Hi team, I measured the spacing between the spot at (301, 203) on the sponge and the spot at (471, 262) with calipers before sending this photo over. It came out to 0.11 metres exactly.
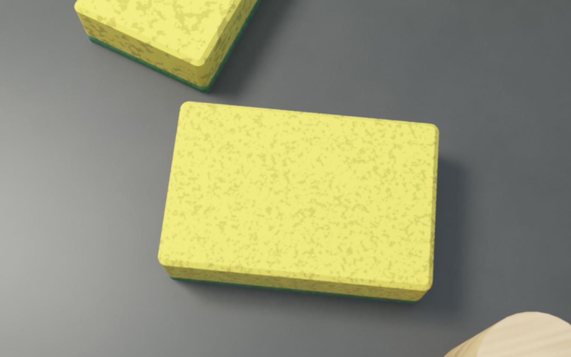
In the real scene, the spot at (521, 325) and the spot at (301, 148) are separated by 0.15 metres, point to point.
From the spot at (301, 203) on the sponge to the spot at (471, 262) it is 0.11 metres.
